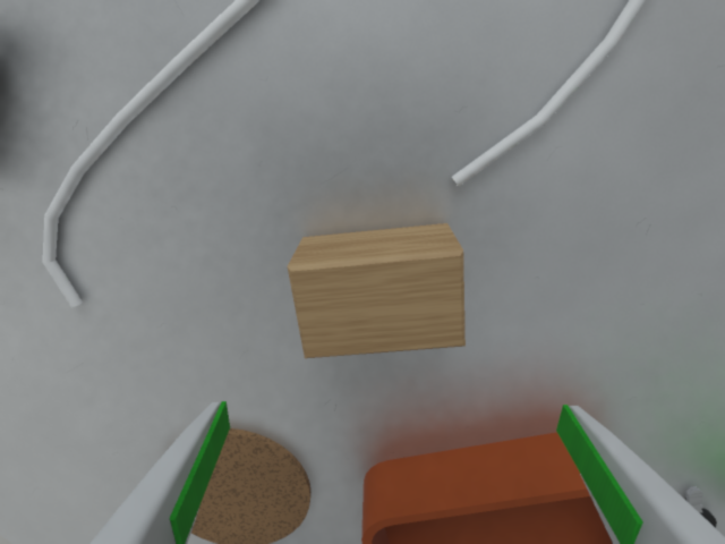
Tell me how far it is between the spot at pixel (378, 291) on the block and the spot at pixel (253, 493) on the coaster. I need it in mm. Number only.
162
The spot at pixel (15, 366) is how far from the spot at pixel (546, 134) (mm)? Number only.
273
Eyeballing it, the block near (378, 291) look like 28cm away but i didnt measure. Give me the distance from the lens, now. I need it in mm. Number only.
149
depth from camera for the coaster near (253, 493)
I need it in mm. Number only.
236
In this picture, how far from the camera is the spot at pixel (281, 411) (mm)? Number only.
218
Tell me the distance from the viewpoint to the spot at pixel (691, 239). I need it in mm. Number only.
177
